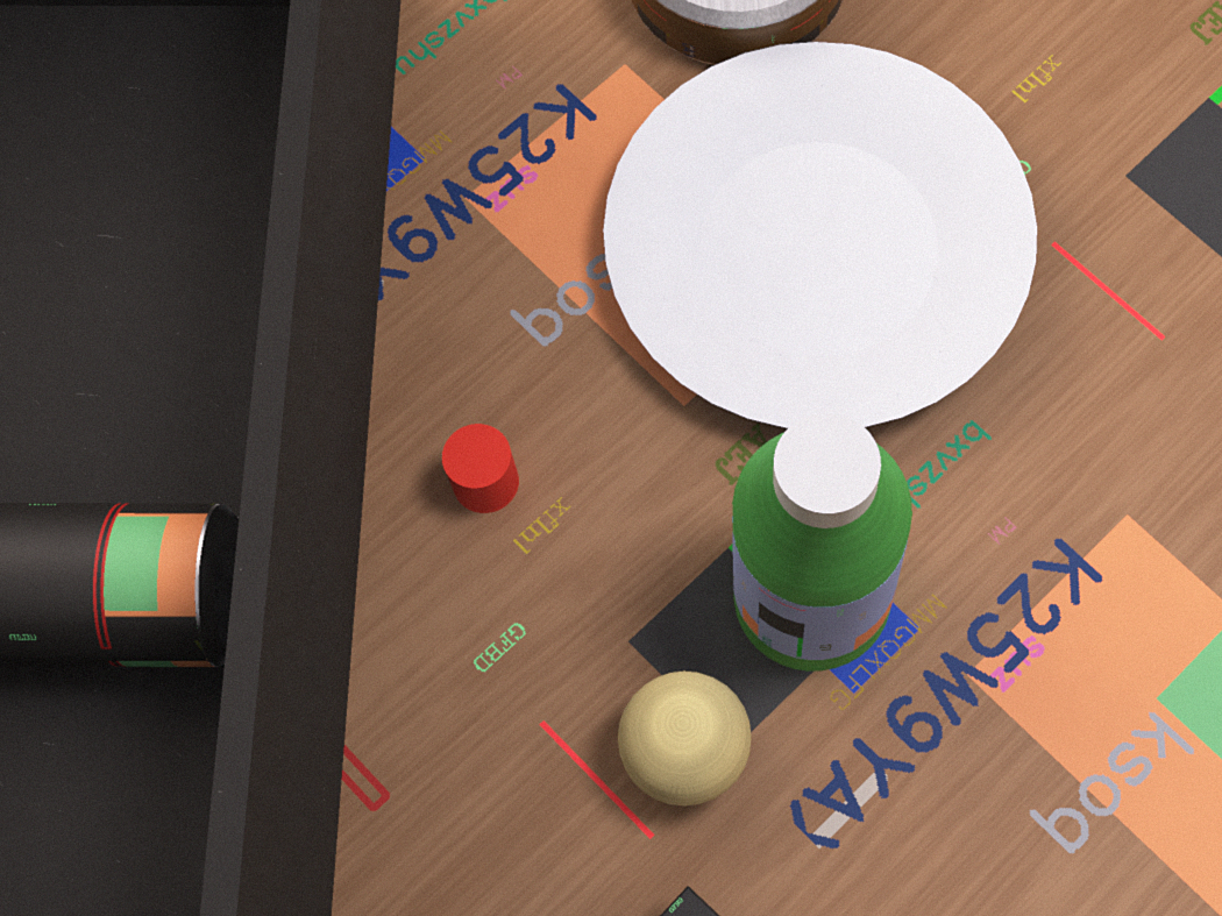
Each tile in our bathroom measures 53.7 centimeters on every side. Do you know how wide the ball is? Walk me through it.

Distance from the camera: about 61.9 cm
Edge pixels: (618, 738), (750, 738)
Size in the image = 750 - 618 = 132 px
Focal length: about 1970 px
True size = distance from the camera * size in the image / focal length = 61.9 * 132 / 1970 = 4.1 cm
